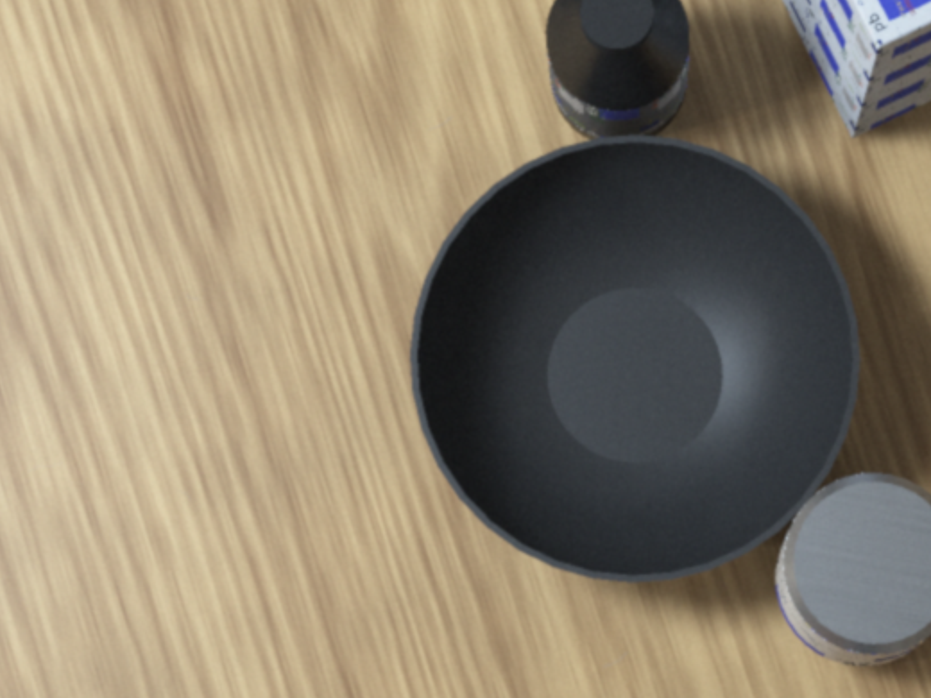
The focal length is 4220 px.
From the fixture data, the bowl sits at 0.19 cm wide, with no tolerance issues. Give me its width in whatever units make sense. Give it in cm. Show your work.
0.19 cm can't be right, so I'll go by the picture.
Distance: about 179.3 cm
Opposite edges: (477, 201), (792, 516)
Span in the image = sqrt((792 - 477)^2 + (516 - 201)^2) = 445 px
Actual span = distance * span in the image / focal length = 179.3 * 445 / 4220 = 18.9 cm
